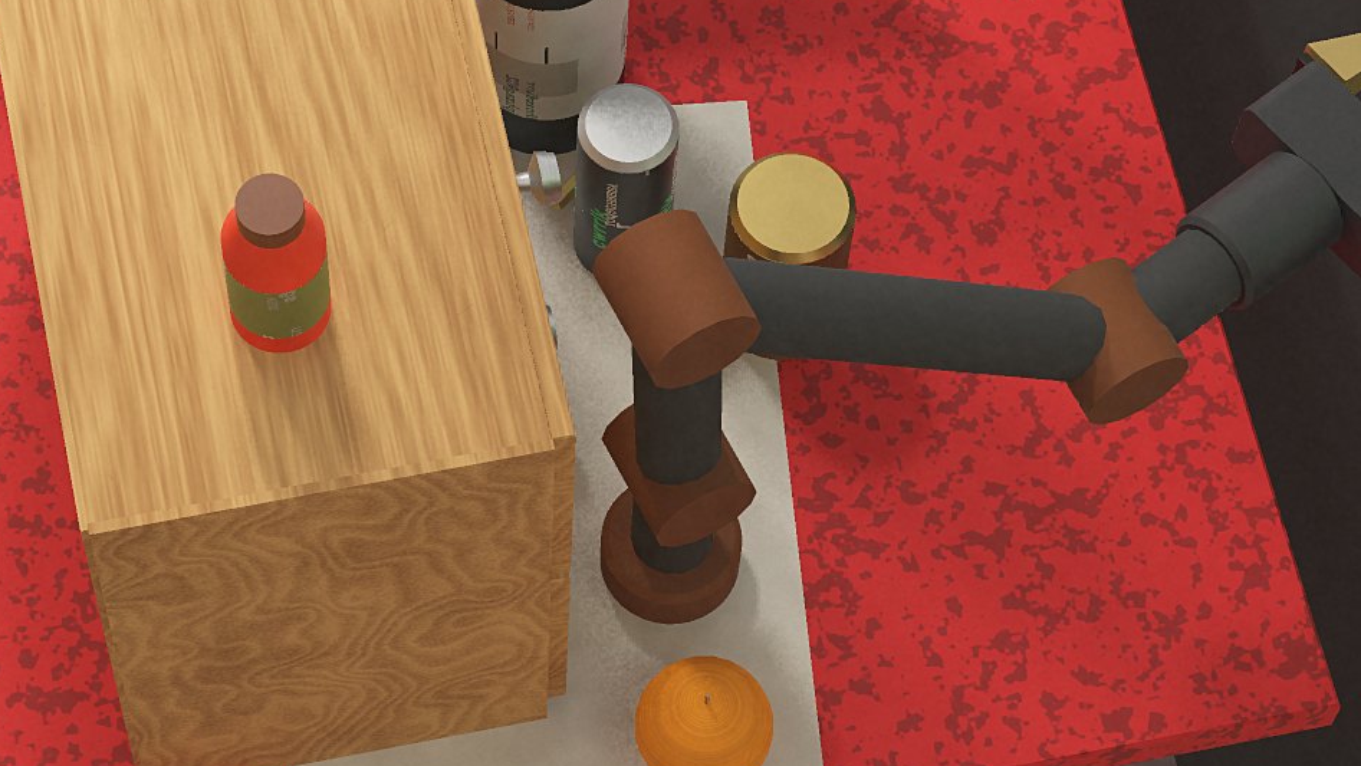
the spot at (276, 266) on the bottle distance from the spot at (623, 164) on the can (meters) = 0.38
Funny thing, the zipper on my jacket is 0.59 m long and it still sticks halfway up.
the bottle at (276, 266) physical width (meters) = 0.04
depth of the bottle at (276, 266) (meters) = 1.78
